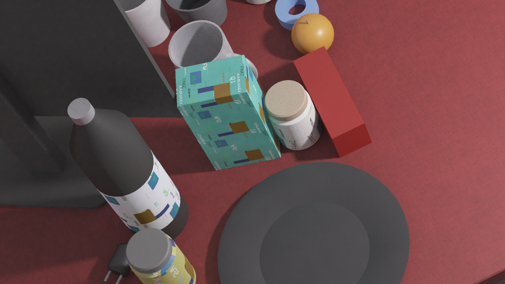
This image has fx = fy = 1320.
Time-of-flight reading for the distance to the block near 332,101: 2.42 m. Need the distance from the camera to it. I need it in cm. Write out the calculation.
Distance from the camera ≈ 242.0 cm (given)
Answer: 242.0 cm
